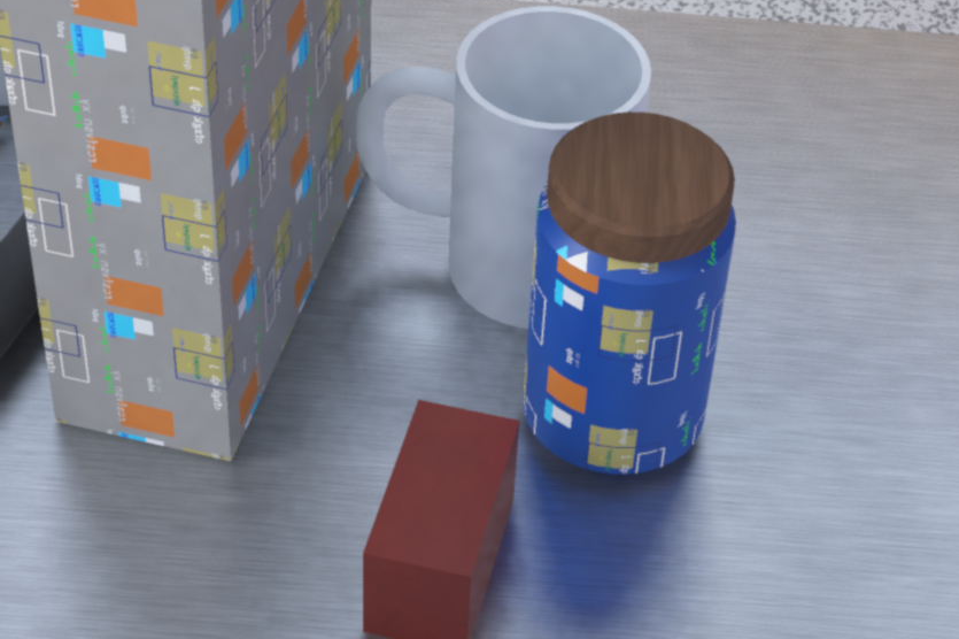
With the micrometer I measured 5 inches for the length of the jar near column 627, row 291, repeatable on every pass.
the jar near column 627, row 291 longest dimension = 5 inches
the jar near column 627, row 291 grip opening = 2.5 inches
